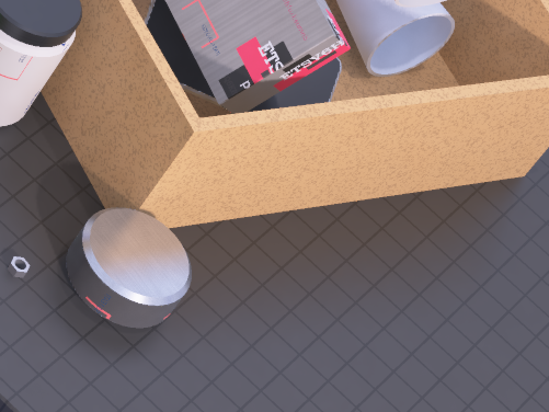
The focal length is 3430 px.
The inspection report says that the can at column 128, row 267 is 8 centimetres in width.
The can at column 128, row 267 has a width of 8 centimetres.
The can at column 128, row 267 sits 228 centimetres from the camera.
